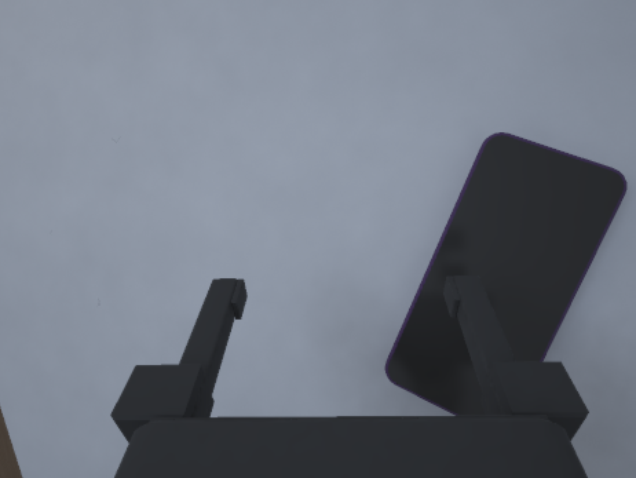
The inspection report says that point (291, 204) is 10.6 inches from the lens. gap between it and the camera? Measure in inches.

10.6

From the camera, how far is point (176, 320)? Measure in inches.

11.6

